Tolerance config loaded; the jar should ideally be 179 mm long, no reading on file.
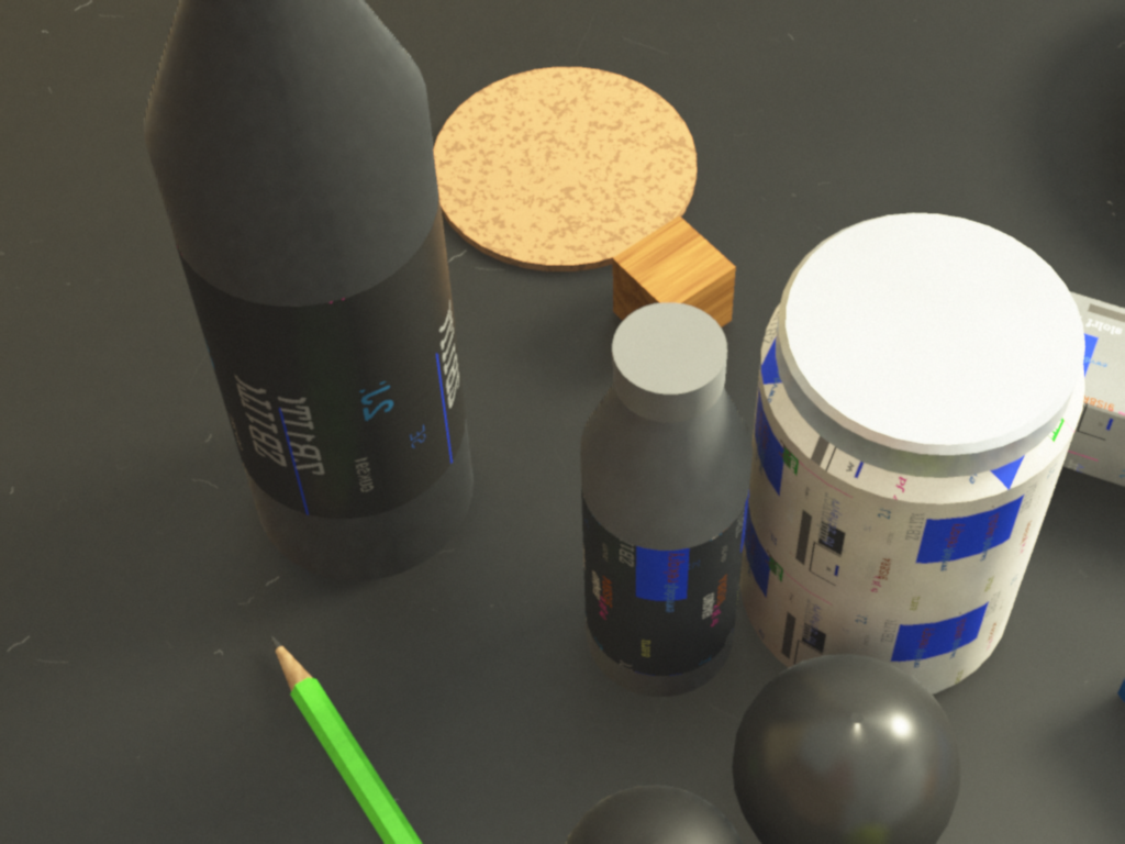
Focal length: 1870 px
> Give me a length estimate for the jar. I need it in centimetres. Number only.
13.6
